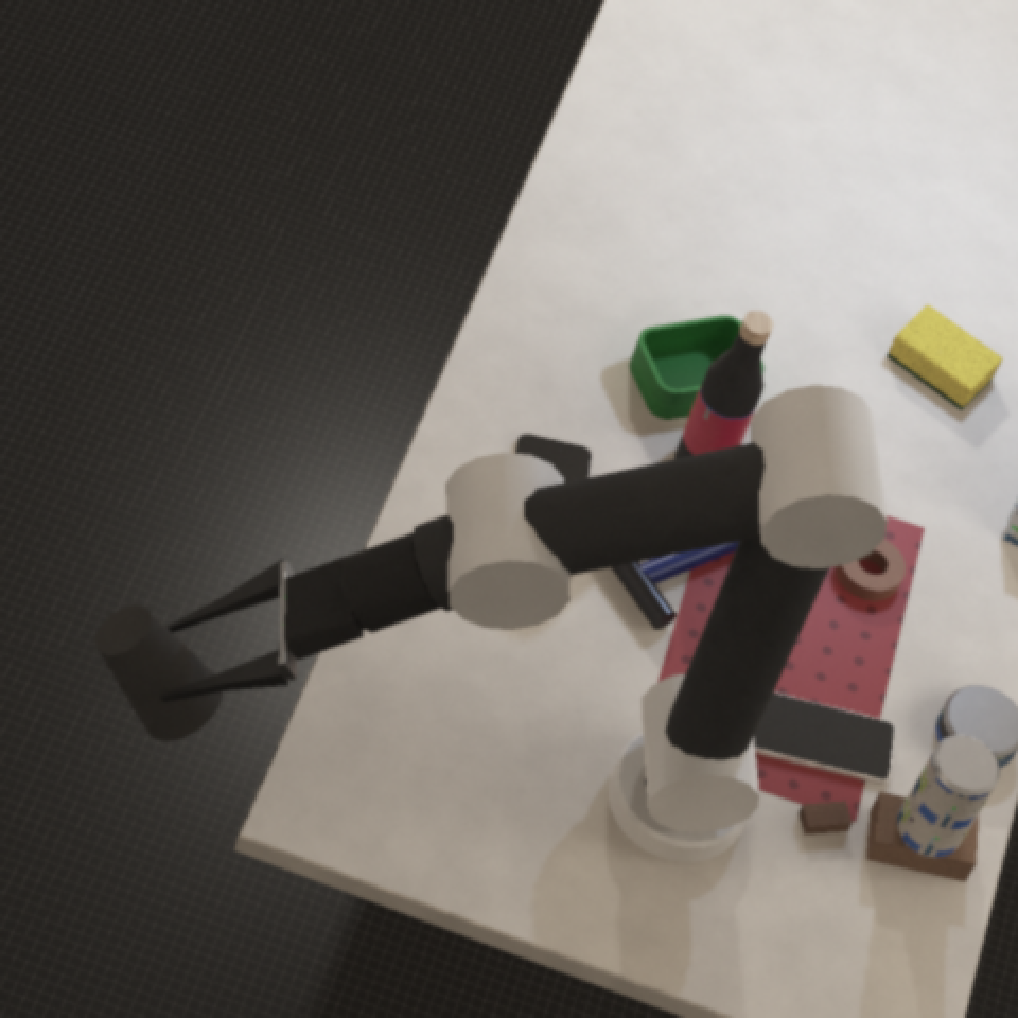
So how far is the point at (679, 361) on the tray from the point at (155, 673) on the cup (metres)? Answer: 0.82 m
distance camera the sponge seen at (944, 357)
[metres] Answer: 3.36 m
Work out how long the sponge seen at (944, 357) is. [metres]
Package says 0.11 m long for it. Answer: 0.11 m
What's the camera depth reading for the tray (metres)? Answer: 3.38 m
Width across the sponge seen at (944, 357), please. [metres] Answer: 0.08 m
